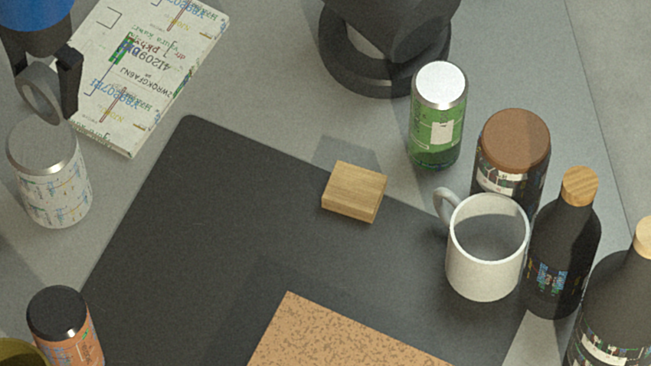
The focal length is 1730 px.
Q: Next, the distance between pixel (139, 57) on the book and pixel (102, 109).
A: 0.07 meters
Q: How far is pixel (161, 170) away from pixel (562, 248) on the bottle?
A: 0.43 meters
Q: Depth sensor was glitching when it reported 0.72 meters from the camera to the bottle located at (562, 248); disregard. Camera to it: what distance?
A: 1.51 meters
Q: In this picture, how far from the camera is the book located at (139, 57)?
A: 1.75 meters
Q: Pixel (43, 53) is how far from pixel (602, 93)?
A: 1.37 meters
